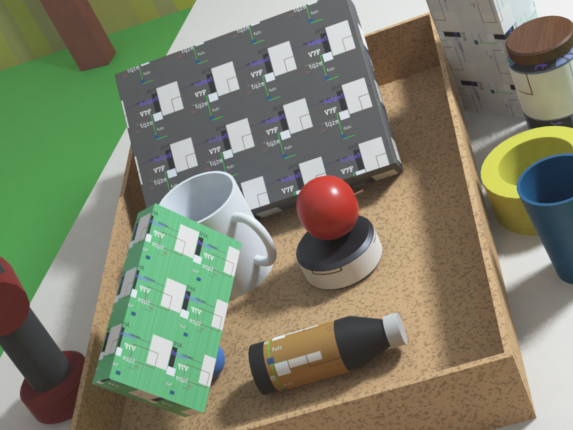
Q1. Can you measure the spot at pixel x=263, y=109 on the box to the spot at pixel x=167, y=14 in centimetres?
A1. 273.8 centimeters.

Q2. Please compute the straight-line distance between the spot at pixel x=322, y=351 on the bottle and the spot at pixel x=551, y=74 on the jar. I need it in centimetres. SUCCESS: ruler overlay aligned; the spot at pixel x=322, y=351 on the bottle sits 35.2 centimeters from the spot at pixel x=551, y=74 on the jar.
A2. 35.2 centimeters.

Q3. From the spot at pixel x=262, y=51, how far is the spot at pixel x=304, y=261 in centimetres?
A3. 25.5 centimeters.

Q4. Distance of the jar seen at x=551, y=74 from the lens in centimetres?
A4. 106.4 centimeters.

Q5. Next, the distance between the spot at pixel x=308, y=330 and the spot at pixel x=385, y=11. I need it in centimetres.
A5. 64.9 centimeters.

